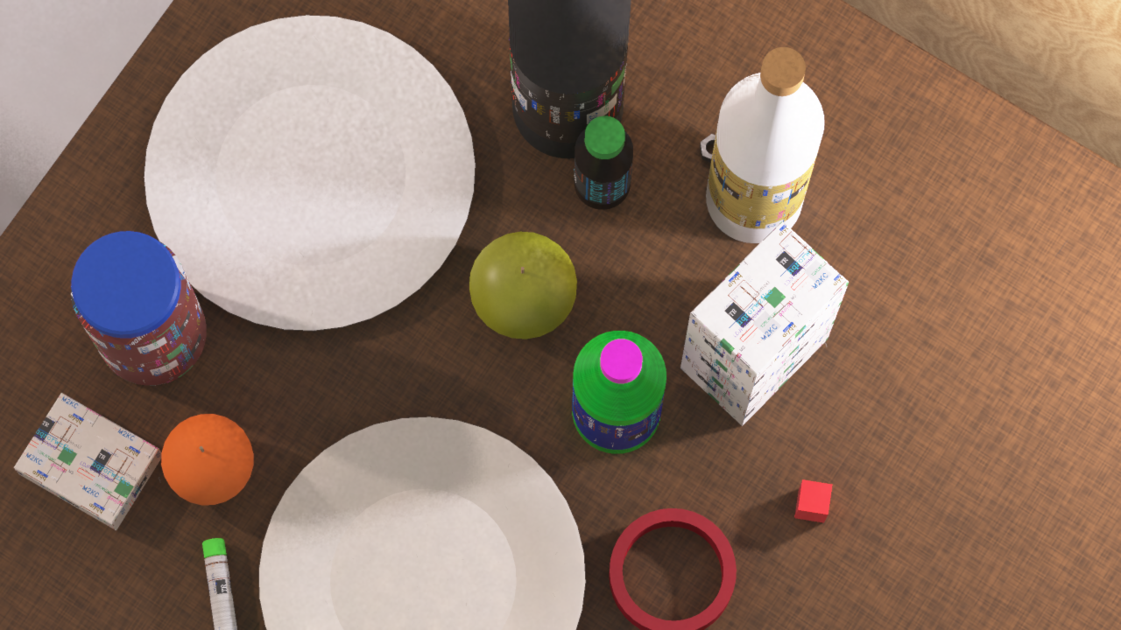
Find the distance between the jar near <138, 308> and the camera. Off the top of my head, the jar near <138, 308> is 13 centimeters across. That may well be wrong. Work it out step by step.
Physical size ≈ 8.2 cm
Edge pixels: (90, 337), (188, 278)
Size in the image = sqrt((188 - 90)^2 + (337 - 278)^2) = 114 px
Focal length ≈ 2910 px
Depth = focal length * physical size / size in the image = 2910 * 8.2 / 114 = 209.3 cm
